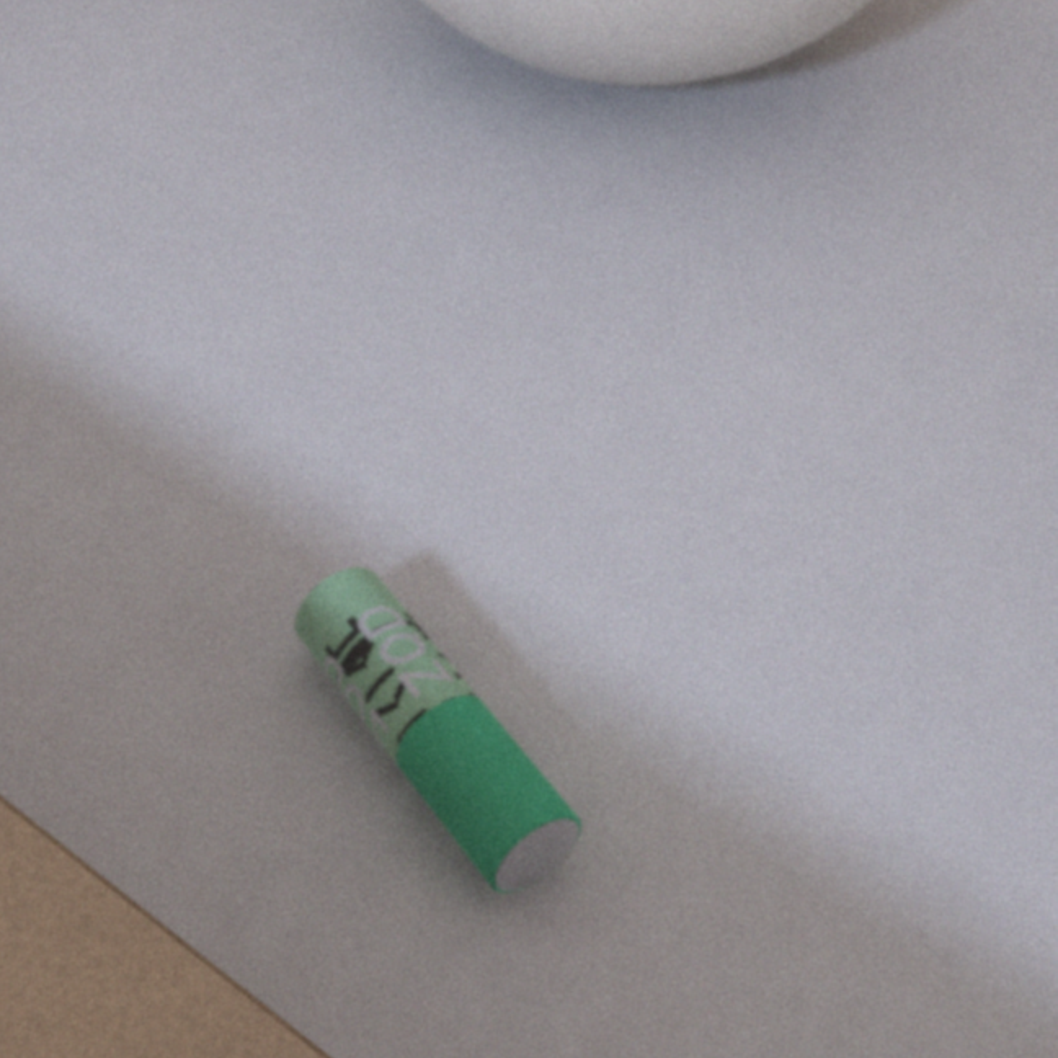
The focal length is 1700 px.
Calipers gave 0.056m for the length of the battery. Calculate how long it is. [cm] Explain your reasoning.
Actual size ≈ 5.6 cm, as given
There's nothing to calculate: the length is 5.6 cm.
